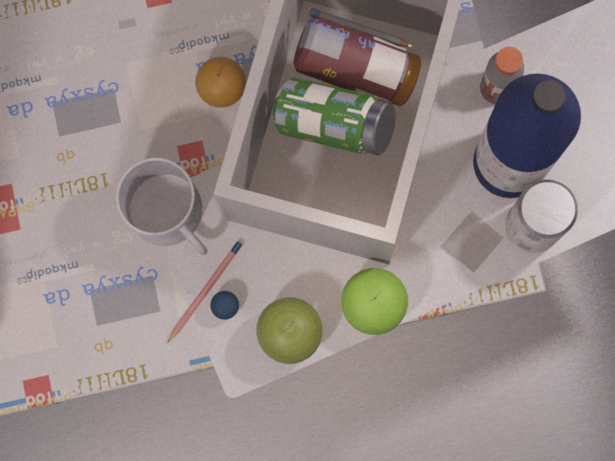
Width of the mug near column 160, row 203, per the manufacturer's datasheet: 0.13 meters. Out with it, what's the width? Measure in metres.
Using the given value, 0.13 meters.
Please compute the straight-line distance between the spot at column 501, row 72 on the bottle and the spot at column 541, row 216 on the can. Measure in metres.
It comes to 0.23 meters.
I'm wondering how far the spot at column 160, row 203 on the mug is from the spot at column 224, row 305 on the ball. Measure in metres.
It comes to 0.2 meters.
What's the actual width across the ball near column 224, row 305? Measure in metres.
0.04 meters
